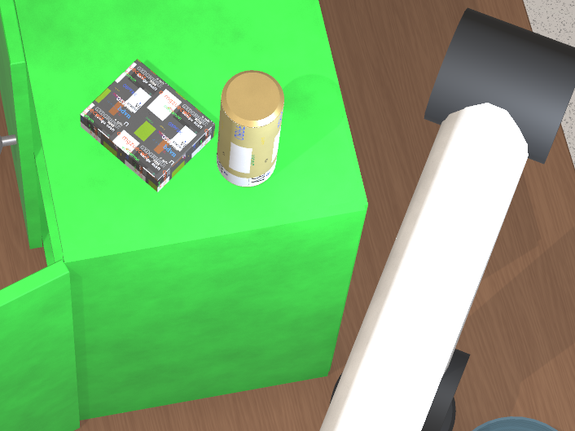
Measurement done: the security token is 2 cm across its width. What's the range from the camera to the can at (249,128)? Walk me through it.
True size: about 5.2 cm
Edge pixels: (219, 124), (279, 132)
Size in the image = sqrt((279 - 219)^2 + (132 - 124)^2) = 61 px
Focal length: about 2430 px
Depth = focal length * true size / size in the image = 2430 * 5.2 / 61 = 207.1 cm
